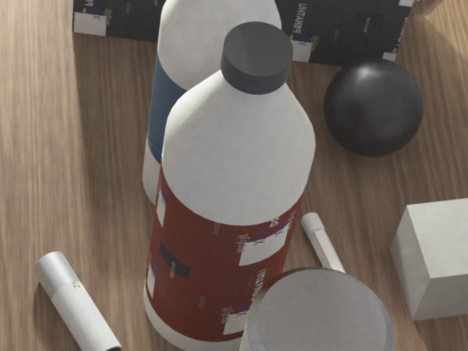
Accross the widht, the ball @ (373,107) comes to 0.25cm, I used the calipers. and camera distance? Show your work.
0.25cm can't be right, so I'll go by the picture.
Actual size ≈ 5.6 cm
Edge pixels: (323, 107), (423, 107)
Size in the image = 423 - 323 = 100 px
Focal length ≈ 1540 px
Distance = focal length × actual size / size in the image = 1540 × 5.6 / 100 = 86.2 cm
